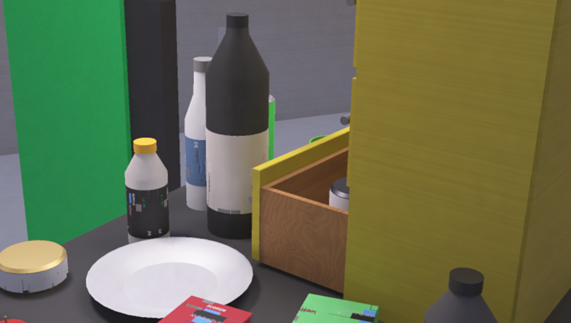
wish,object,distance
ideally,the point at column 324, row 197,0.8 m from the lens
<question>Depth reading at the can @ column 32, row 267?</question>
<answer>0.902 m</answer>
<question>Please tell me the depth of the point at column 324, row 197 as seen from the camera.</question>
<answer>1.069 m</answer>
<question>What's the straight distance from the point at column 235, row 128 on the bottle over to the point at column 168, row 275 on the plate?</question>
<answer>0.213 m</answer>
